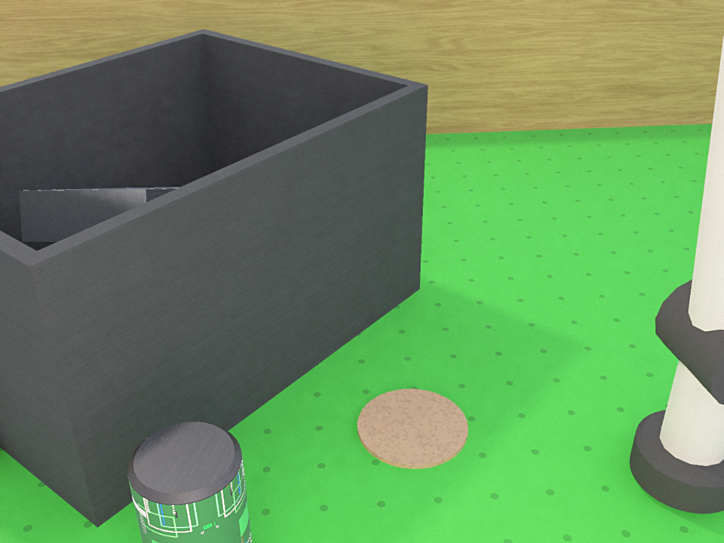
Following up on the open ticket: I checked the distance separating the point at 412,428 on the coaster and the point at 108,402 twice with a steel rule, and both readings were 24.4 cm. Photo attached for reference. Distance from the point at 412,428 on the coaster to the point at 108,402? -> 24.4 cm.
